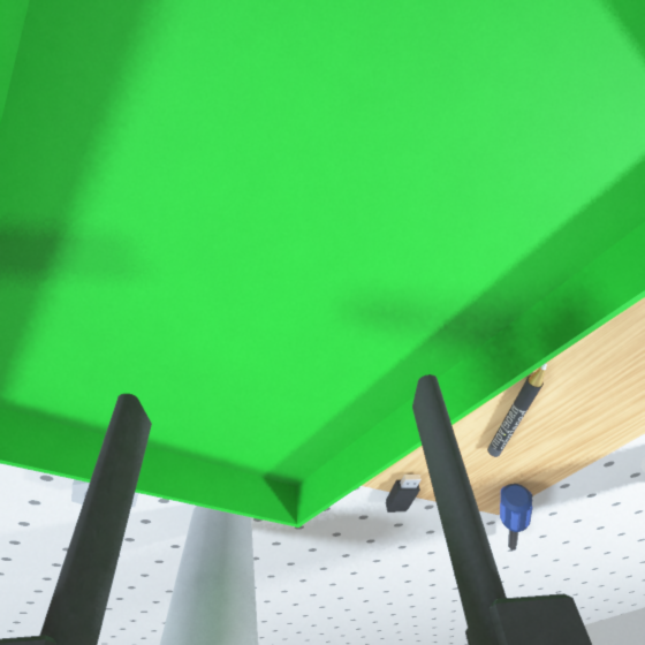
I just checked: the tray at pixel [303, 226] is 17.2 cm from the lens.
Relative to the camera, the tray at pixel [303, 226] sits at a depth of 17.2 cm.
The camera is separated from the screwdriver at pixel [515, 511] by 32.9 cm.
